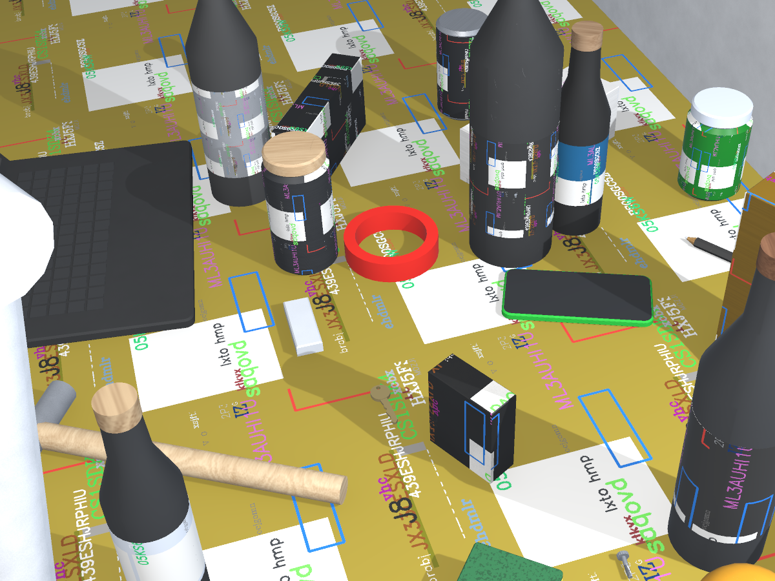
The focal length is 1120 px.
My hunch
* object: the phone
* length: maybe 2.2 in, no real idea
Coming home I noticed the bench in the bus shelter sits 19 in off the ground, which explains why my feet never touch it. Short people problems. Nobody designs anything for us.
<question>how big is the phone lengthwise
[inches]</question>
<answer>5.8</answer>
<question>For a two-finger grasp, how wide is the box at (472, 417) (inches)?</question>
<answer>3.5</answer>
